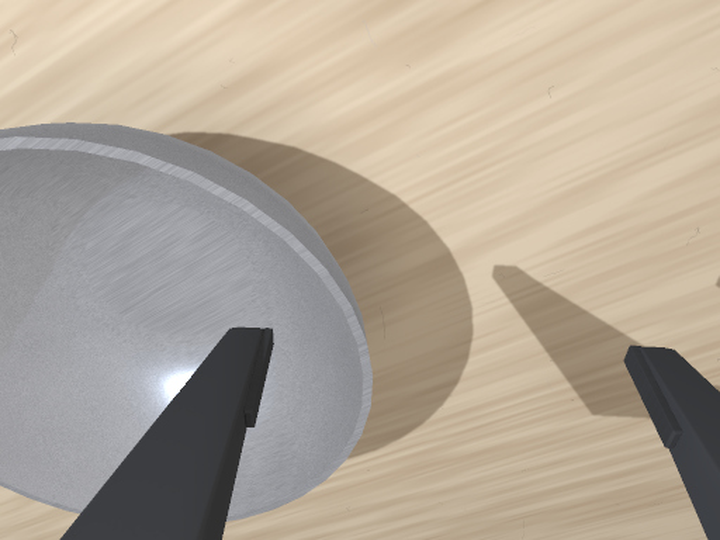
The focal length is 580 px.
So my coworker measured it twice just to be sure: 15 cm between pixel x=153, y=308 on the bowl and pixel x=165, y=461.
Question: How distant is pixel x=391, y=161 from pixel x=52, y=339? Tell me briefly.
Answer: It comes to 14 cm.

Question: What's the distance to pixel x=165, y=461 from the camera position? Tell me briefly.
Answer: The camera is 7 cm from pixel x=165, y=461.

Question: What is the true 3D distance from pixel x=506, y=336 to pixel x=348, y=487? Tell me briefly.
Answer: Straight line: 11 cm.

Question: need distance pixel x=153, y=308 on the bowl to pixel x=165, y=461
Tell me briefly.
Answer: Straight line: 15 cm.

